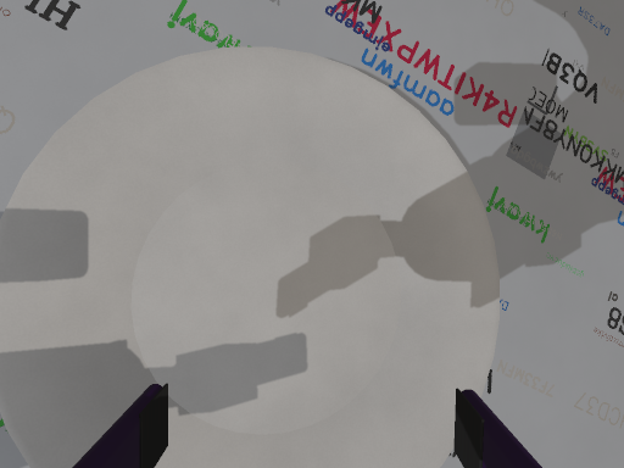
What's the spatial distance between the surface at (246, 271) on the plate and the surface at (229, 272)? ~0.8 centimetres.
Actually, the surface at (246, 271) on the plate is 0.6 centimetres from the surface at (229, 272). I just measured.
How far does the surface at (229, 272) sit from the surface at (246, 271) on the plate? 0.6 centimetres.
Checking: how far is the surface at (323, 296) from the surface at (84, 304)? ~7.9 centimetres.
